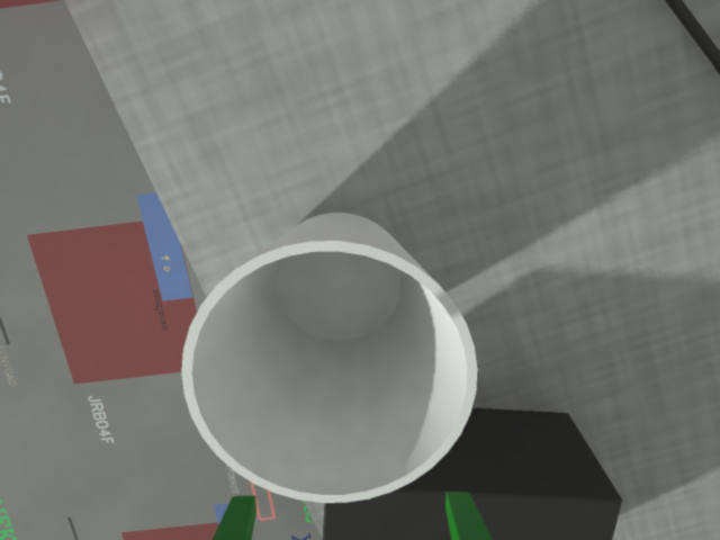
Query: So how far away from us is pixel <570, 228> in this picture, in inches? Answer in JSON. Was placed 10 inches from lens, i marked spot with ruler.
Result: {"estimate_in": 10}
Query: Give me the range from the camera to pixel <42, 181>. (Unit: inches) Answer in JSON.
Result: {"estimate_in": 10}
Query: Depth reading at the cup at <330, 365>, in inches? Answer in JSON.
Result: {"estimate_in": 10}
